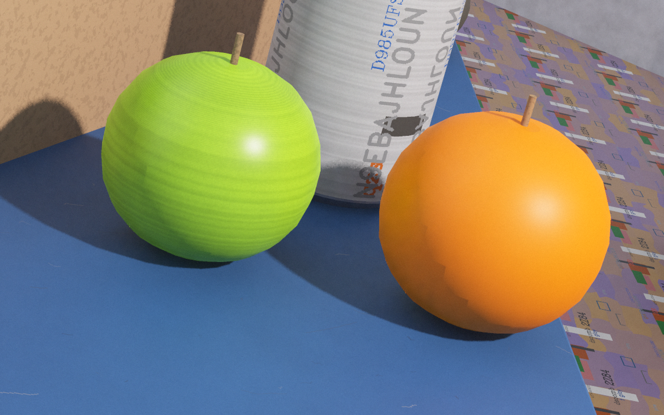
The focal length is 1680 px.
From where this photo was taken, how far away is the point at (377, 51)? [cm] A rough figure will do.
60
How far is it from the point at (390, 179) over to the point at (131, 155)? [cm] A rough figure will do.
8
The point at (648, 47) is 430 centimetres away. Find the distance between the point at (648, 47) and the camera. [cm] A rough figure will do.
430
